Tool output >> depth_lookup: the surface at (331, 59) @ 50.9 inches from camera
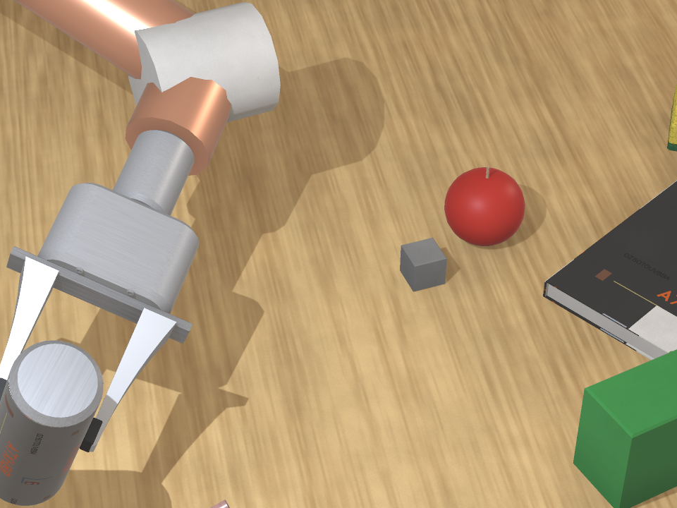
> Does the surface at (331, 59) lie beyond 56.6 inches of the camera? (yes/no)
No.
